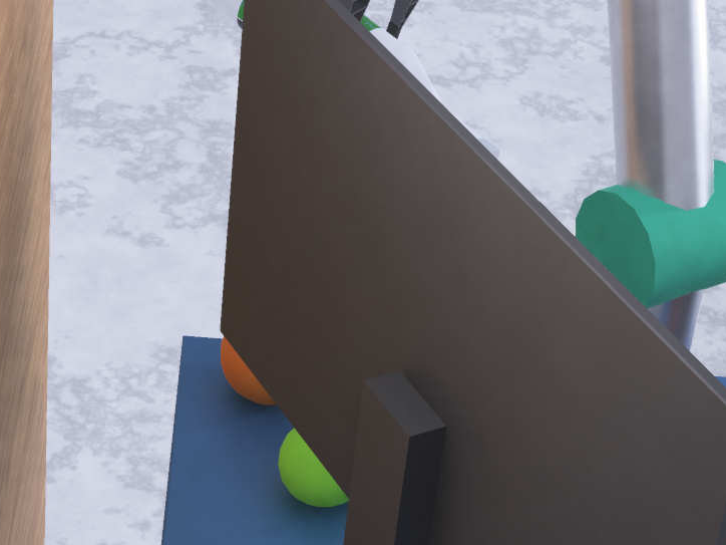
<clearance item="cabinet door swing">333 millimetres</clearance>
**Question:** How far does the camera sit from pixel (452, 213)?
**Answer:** 1250 millimetres

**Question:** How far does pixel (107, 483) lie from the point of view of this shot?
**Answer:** 2781 millimetres

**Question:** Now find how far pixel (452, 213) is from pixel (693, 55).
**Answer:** 411 millimetres

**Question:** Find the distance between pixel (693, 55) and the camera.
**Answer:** 1597 millimetres

